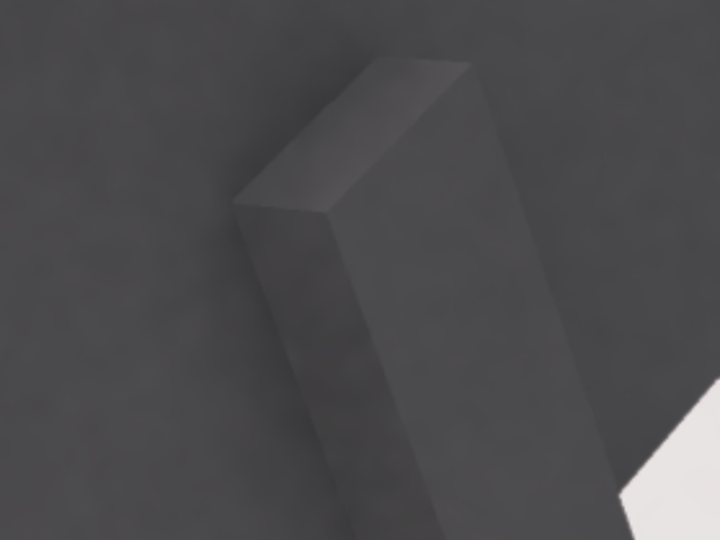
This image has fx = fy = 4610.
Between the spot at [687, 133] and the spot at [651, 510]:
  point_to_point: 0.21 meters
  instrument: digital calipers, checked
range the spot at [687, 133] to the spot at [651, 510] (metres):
0.21
